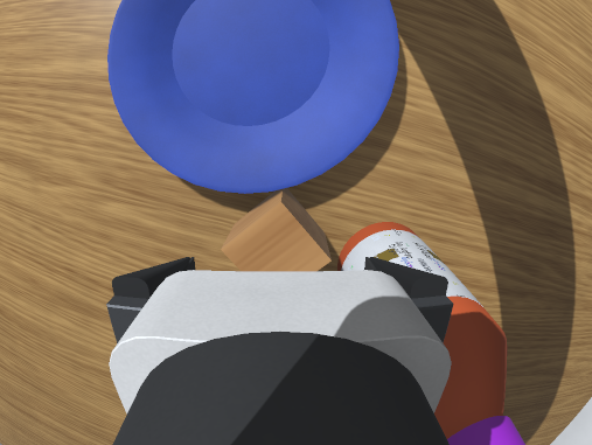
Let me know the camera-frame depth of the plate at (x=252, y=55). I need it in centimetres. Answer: 16.2 centimetres.
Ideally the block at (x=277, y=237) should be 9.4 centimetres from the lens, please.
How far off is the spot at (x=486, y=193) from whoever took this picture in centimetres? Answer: 19.4 centimetres.
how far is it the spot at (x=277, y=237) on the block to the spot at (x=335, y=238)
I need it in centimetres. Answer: 5.7 centimetres.
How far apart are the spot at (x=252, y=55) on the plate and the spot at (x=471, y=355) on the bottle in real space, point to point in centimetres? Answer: 17.9 centimetres.
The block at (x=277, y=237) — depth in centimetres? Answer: 15.9 centimetres.
